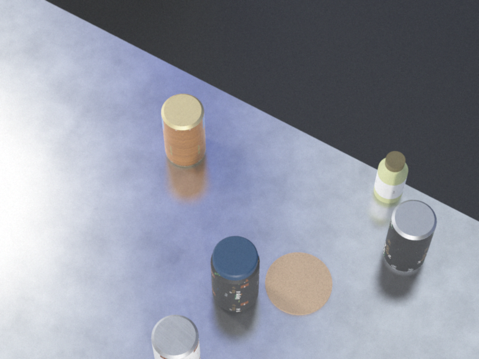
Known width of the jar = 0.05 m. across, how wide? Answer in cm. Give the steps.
Physical span ≈ 5.0 cm (your figure)
Answer: 5.0 cm
